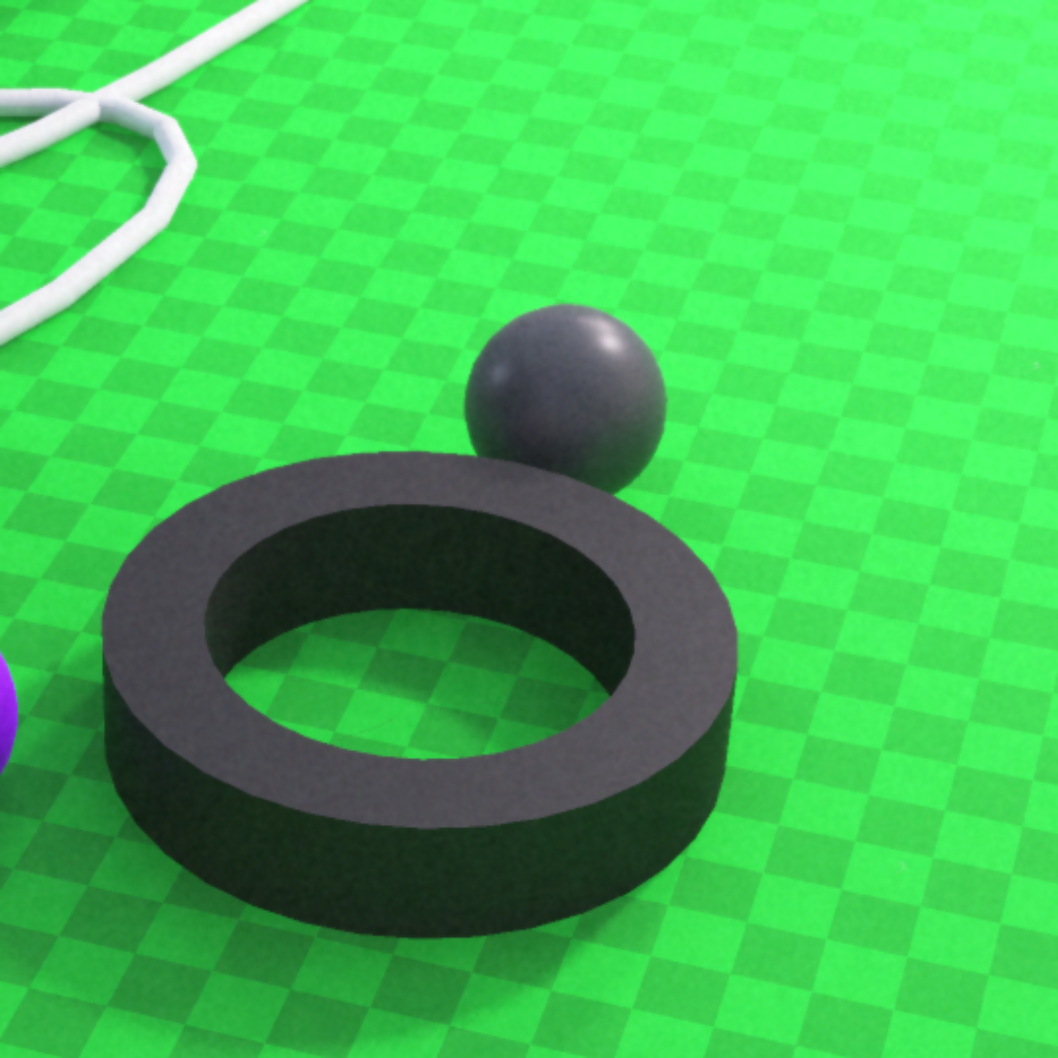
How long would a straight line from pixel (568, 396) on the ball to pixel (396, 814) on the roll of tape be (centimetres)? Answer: roughly 12.1 cm
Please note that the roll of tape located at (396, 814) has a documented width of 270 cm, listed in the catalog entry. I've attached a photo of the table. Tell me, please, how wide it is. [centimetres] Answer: That 270 cm doesn't fit this picture. I'd estimate 10.8 cm.
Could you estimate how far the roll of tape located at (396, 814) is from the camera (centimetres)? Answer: roughly 53.3 cm
